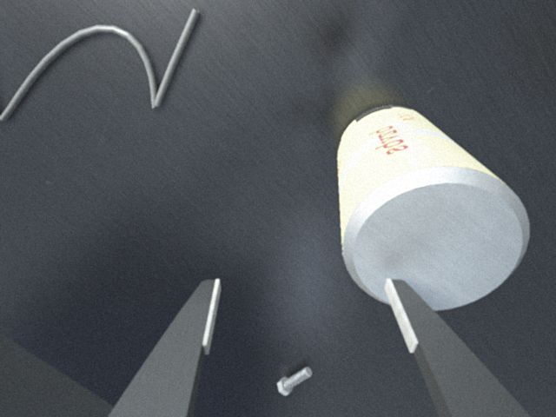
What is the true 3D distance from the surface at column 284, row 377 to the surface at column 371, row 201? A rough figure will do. Approximately 0.32 metres.
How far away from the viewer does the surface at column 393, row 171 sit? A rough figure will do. Approximately 0.11 metres.
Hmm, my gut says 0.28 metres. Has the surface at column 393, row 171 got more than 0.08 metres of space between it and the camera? Yes.
